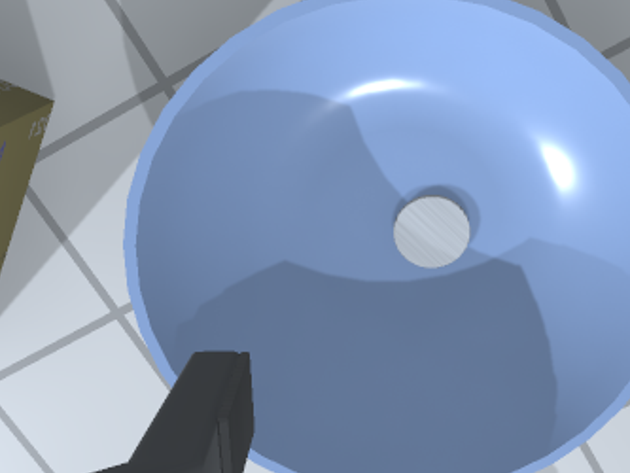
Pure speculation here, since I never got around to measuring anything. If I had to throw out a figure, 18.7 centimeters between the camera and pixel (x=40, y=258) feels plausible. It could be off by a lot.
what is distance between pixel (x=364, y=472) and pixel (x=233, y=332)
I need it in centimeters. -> 5.2 centimeters
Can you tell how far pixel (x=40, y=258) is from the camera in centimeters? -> 23.1 centimeters
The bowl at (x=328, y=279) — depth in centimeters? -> 22 centimeters
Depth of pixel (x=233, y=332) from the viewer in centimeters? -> 21.4 centimeters
